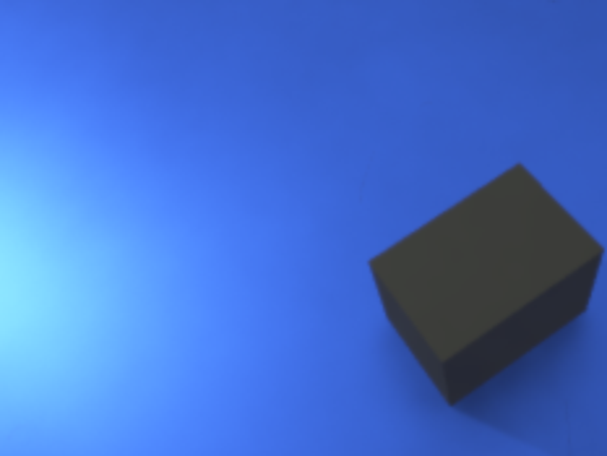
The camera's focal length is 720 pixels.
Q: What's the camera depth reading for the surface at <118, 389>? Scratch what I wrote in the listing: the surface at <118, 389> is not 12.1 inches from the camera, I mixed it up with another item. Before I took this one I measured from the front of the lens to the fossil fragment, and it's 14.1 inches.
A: 8.5 inches
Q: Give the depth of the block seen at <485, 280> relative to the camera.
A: 6.5 inches
